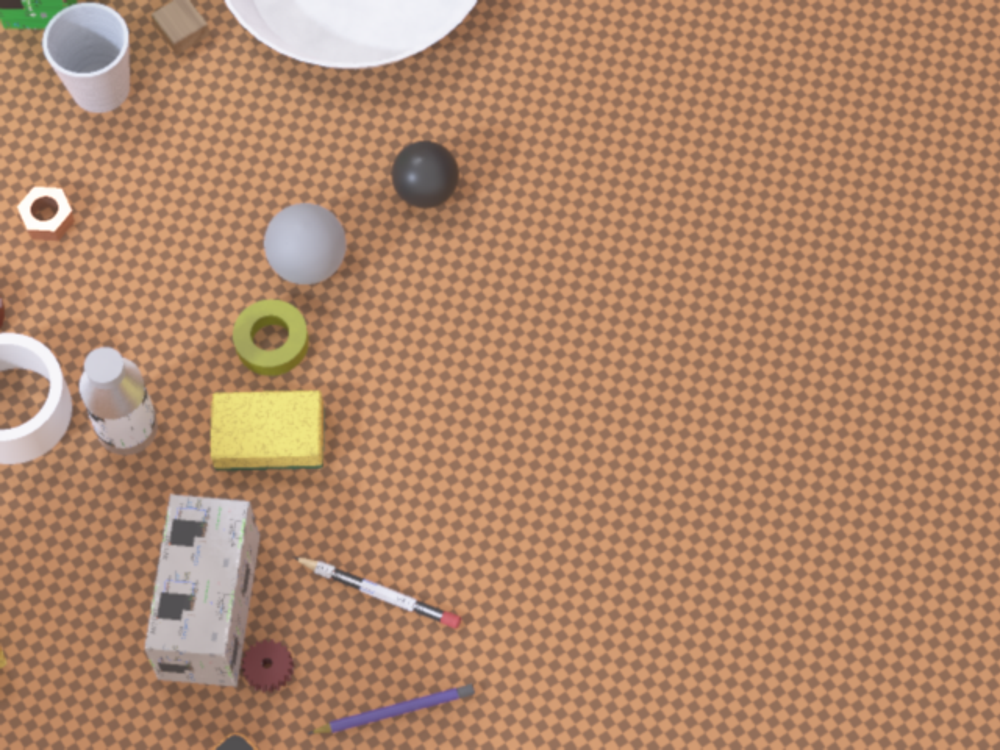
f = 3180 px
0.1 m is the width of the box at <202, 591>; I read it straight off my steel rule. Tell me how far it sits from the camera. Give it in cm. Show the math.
Actual size = 10.0 cm (as stated)
Opposite edges: (154, 583), (249, 597)
Size in the image = sqrt((249 - 154)^2 + (597 - 583)^2) = 96 px
Distance = focal length * actual size / size in the image = 3180 * 10.0 / 96 = 331.2 cm
